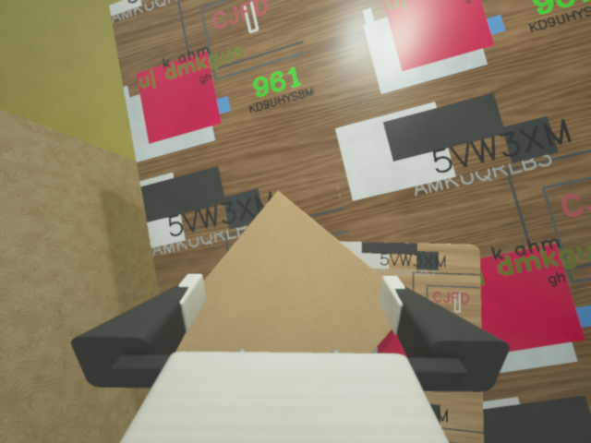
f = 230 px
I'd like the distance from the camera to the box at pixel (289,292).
23.5cm
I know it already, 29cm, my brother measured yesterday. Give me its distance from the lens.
29cm
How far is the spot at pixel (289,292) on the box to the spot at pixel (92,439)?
78.7cm
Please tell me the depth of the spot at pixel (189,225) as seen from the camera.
36cm
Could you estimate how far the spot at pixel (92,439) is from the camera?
60.9cm
